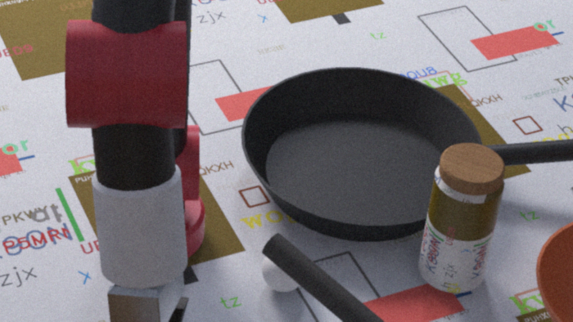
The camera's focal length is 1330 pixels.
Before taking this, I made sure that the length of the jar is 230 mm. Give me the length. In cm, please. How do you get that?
True size ~ 23.0 cm (given)
No estimate is needed, so the answer is 23.0 cm.
